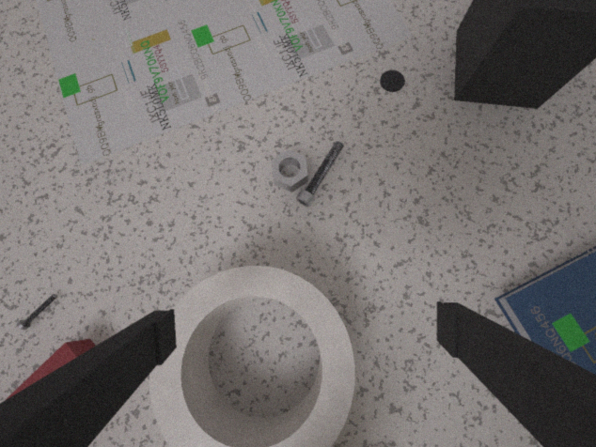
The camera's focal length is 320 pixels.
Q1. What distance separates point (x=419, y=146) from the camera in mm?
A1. Looks like 252 millimetres.

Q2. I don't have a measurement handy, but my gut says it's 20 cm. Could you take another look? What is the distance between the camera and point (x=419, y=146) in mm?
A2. It's about 252 millimetres away.

